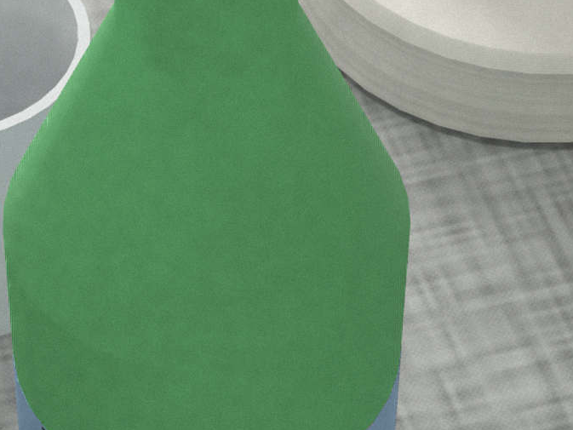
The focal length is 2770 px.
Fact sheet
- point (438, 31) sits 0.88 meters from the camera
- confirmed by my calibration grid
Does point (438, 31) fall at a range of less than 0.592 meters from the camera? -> No.
